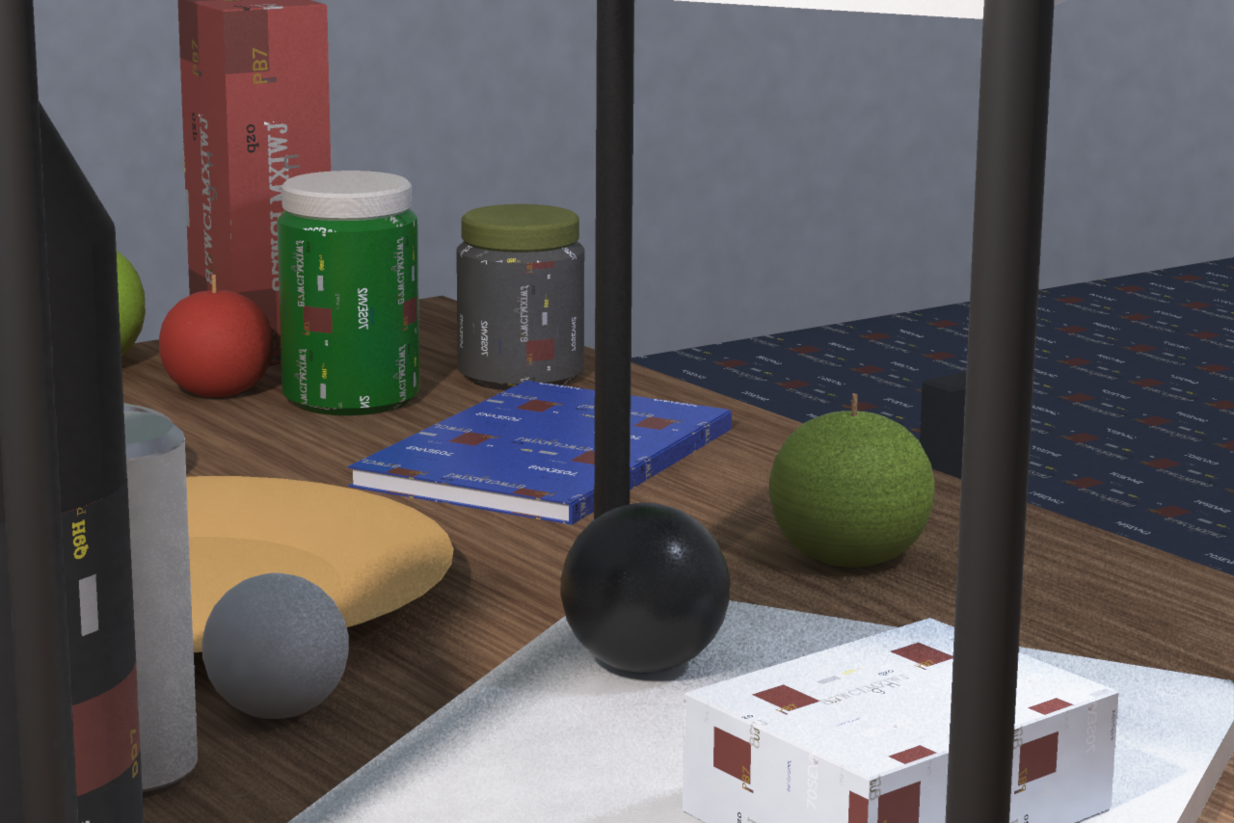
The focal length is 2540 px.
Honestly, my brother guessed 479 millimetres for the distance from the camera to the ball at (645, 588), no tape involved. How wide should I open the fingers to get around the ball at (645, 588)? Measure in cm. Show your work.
Distance from the camera ~ 98.4 cm
Edge pixels: (561, 587), (729, 587)
Span in pixels = 729 - 561 = 168 px
True span = distance from the camera * span in pixels / focal length = 98.4 * 168 / 2540 = 6.5 cm
